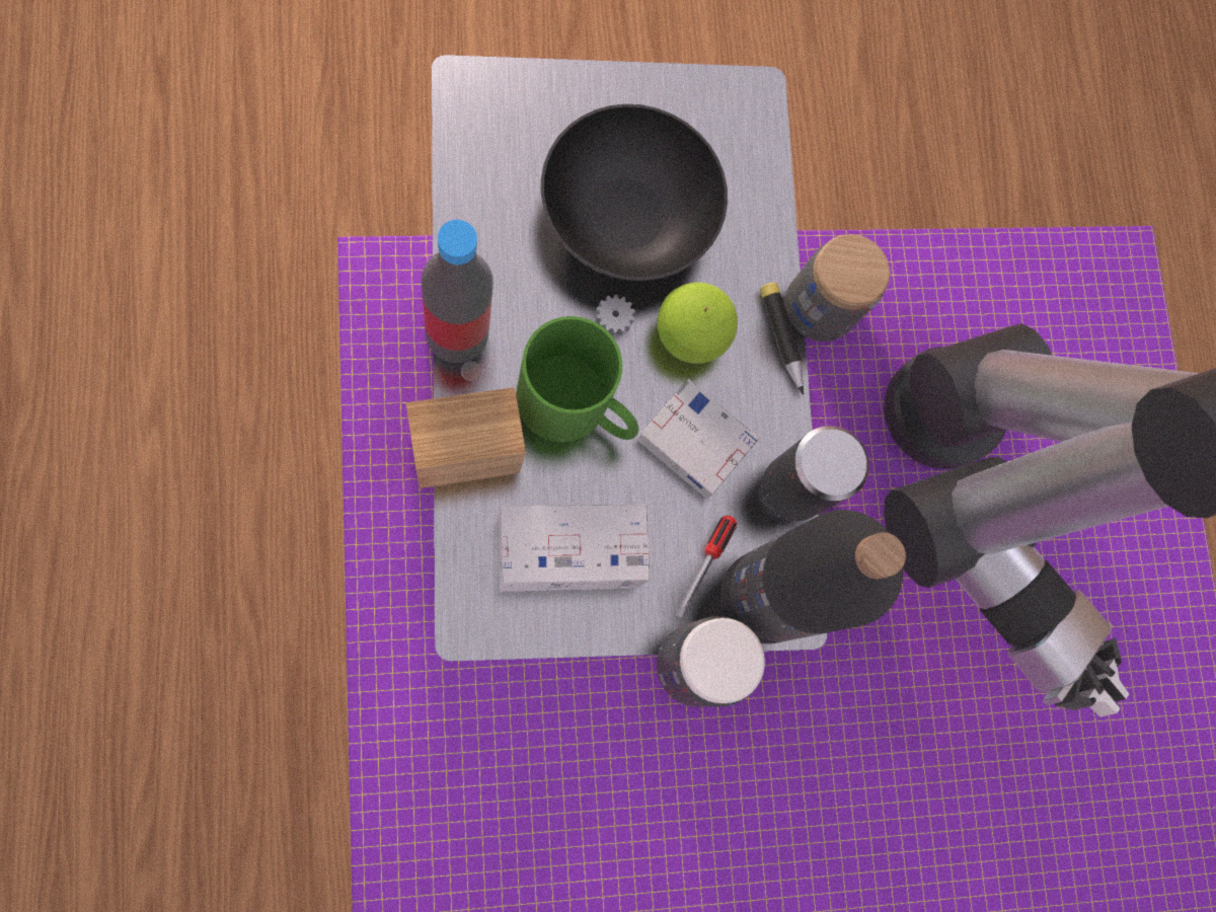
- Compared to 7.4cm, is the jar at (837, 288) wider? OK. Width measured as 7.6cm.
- yes
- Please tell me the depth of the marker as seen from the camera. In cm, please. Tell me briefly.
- 116.9cm.
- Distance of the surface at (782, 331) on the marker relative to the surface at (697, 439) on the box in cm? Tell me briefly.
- Straight line: 14.7cm.
